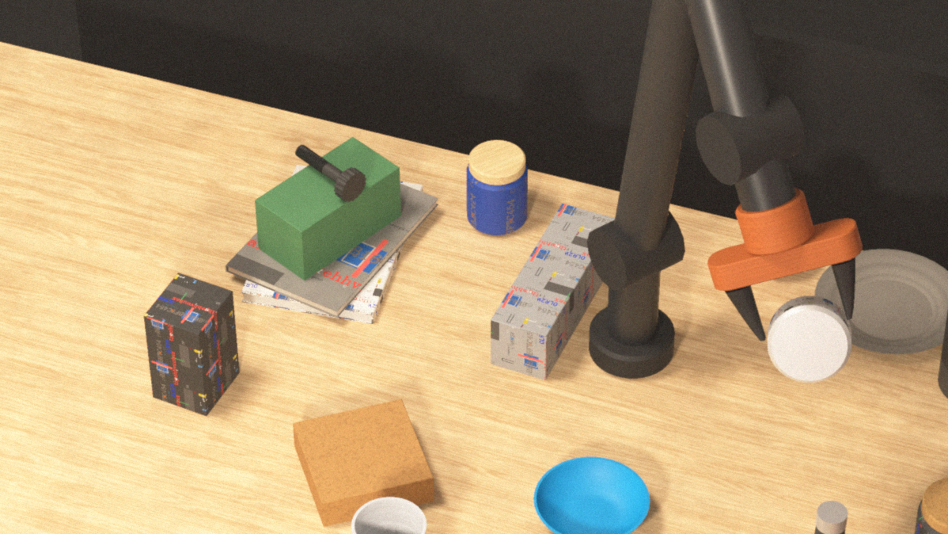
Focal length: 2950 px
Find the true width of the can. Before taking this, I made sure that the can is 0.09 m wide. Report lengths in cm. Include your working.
Actual span = 9.0 cm (your figure)
No estimate is needed, so the answer is 9.0 cm.
